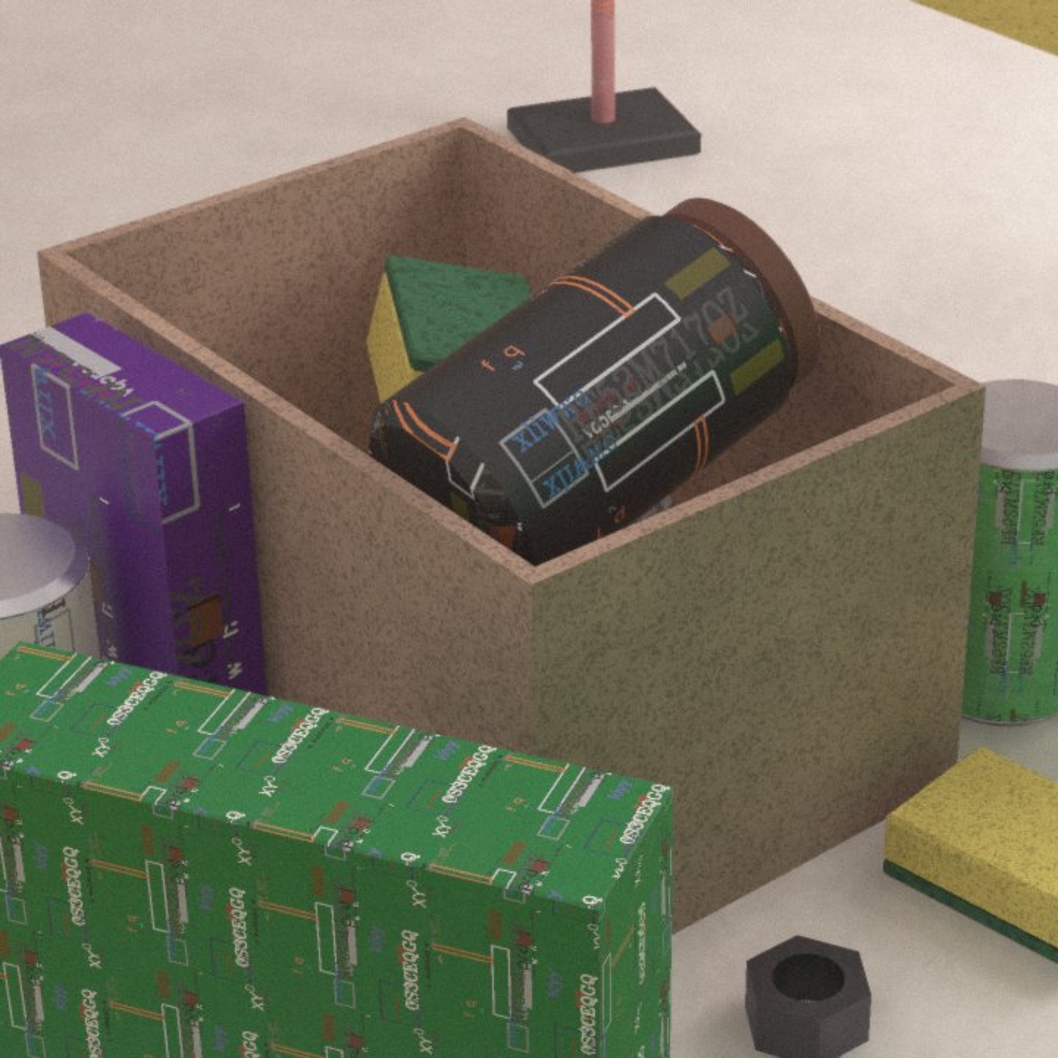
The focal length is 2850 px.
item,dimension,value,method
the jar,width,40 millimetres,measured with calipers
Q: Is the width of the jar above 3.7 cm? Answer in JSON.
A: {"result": true}
